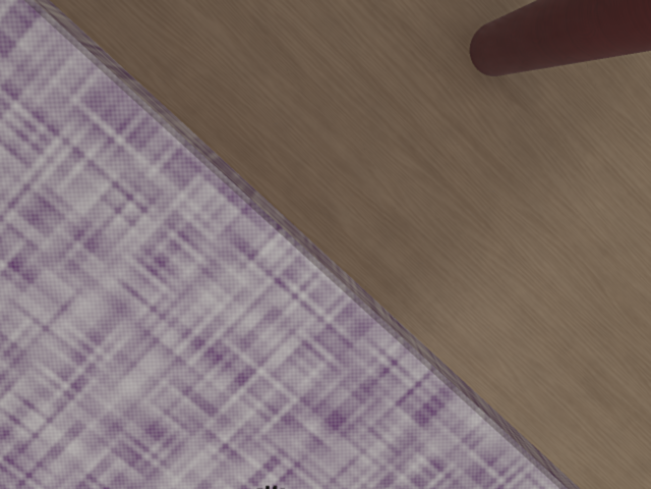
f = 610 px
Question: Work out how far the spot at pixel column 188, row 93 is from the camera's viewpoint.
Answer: ~103.4 cm

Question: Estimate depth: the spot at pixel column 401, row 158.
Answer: ~106.9 cm

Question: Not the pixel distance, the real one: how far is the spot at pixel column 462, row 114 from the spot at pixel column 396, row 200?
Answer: ~18.6 cm

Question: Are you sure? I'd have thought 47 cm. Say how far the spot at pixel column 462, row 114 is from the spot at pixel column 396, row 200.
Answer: ~18.6 cm

